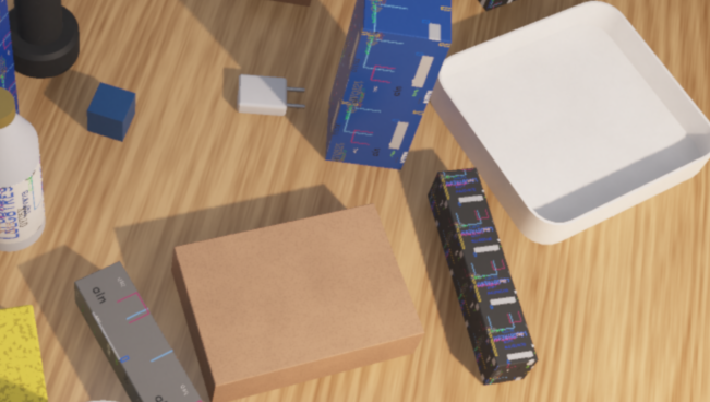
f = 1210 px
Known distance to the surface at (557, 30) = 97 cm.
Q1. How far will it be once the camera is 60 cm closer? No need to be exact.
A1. 37 cm.

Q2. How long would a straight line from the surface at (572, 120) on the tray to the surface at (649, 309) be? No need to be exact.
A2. 16 cm.

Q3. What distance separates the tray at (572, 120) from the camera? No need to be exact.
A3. 93 cm.

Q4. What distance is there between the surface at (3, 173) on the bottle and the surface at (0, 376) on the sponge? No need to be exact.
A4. 12 cm.

